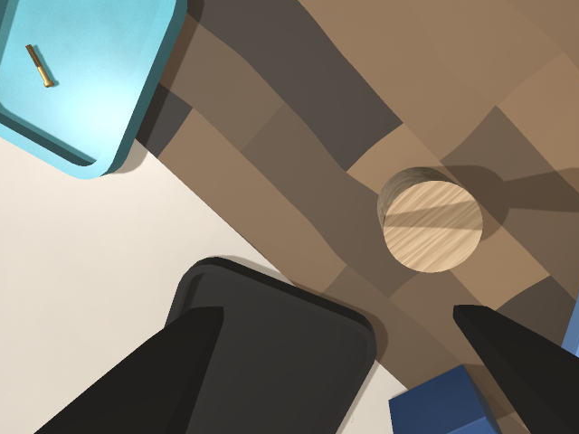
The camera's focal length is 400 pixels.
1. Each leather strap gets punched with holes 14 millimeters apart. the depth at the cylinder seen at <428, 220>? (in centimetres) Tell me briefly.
It's 17.4 cm away.
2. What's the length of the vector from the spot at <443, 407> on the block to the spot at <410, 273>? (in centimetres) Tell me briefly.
roughly 7.5 cm
